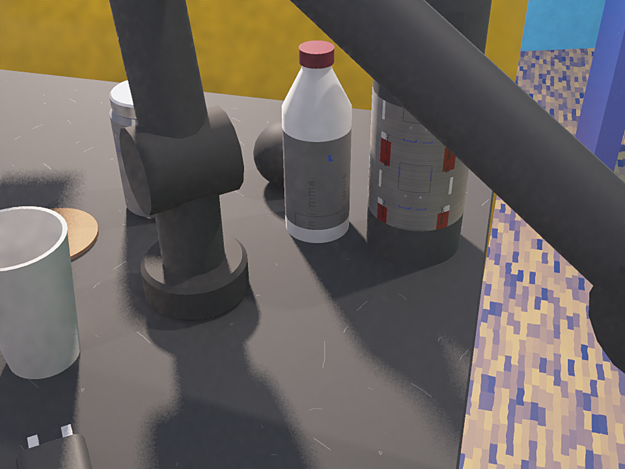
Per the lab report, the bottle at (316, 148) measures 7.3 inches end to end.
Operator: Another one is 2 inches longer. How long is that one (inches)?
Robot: 9.3 inches.
